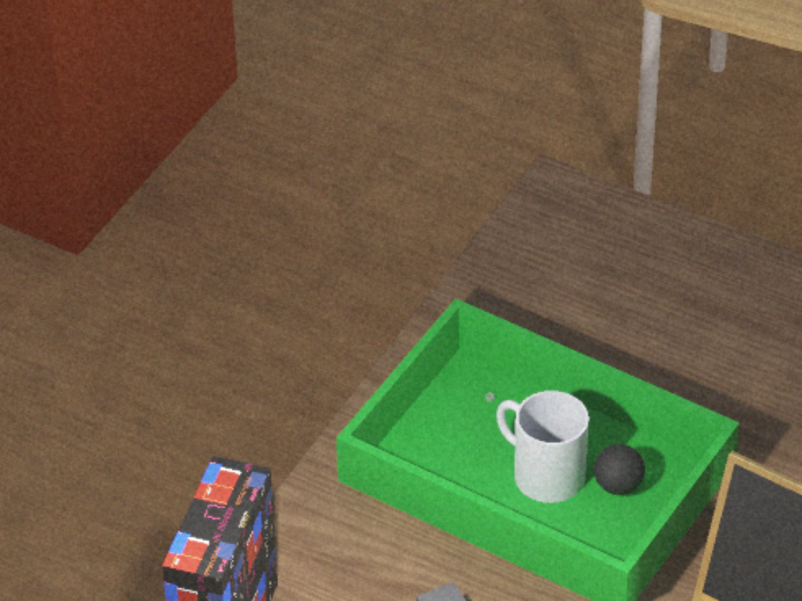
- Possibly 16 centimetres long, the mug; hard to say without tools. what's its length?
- 12 centimetres end to end.
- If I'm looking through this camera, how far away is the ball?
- That's 356 centimetres.
